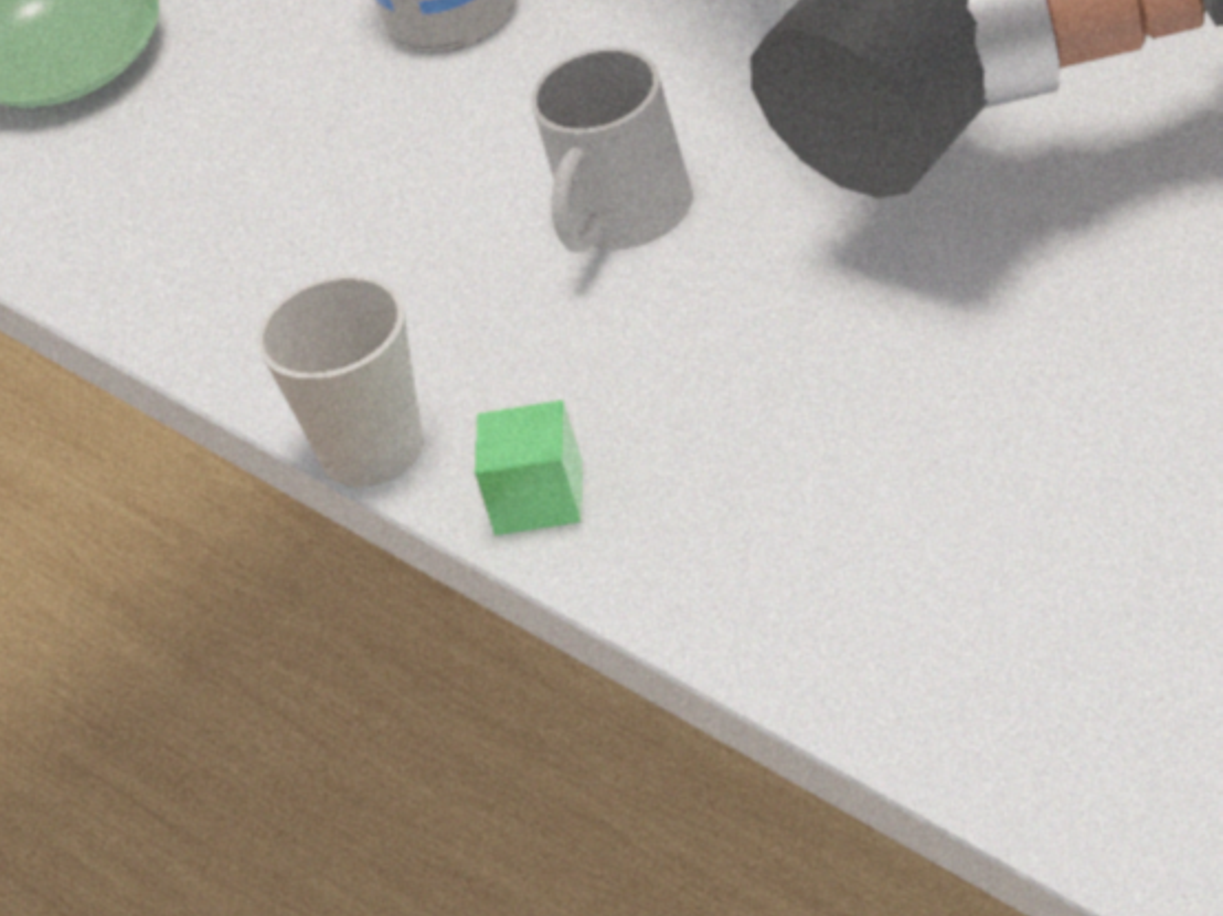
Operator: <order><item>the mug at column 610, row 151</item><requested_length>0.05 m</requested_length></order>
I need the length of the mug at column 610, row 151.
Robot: 0.1 m or so.
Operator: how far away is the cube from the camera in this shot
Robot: Its depth is about 2.94 m.
